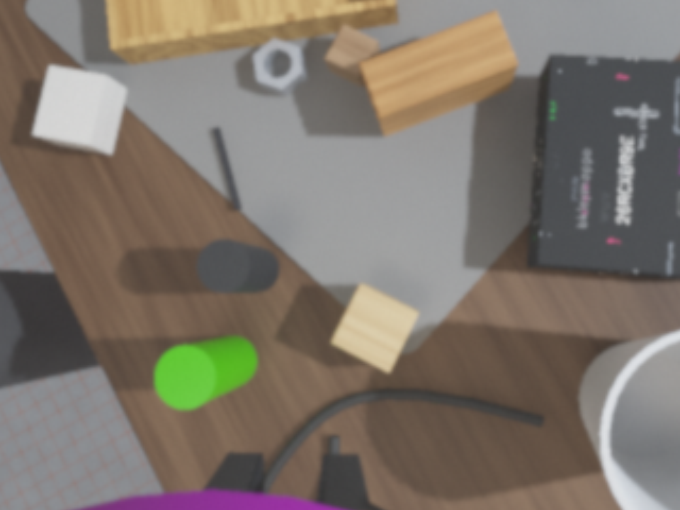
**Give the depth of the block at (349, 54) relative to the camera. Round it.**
35cm

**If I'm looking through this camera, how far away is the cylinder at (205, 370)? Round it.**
30cm

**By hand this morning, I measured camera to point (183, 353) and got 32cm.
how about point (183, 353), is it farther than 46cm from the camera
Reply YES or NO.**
NO

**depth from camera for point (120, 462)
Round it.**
114cm

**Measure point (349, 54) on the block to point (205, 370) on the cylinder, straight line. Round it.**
19cm

